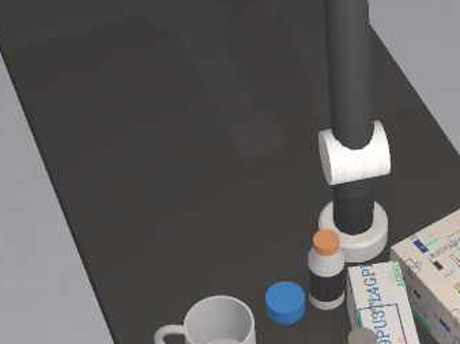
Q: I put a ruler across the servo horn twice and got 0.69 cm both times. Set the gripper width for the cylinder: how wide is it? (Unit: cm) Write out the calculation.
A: Depth ≈ 169.4 cm
Opposite edges: (266, 303), (304, 303)
Apparent size = 304 − 266 = 38 px
Focal length ≈ 1440 px
Physical size = depth × apparent size / focal length = 169.4 × 38 / 1440 = 4.5 cm
